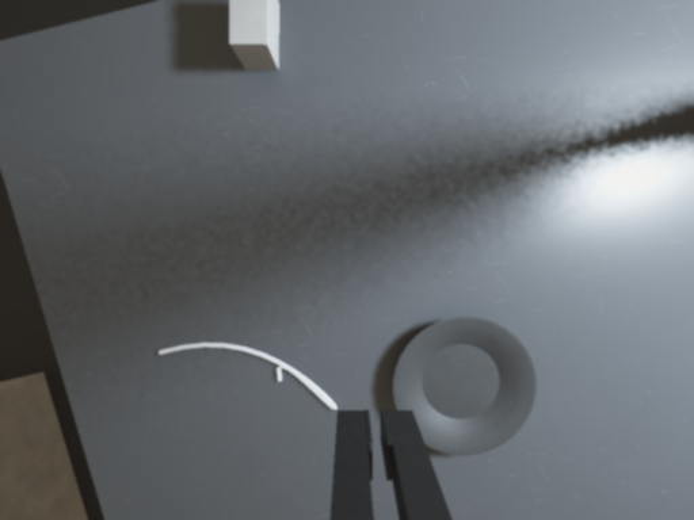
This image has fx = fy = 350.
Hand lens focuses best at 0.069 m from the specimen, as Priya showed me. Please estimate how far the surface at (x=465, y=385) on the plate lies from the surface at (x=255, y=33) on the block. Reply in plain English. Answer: Roughly 0.396 m.
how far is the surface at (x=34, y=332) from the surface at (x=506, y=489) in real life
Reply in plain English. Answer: About 1.4 m, straight-line.
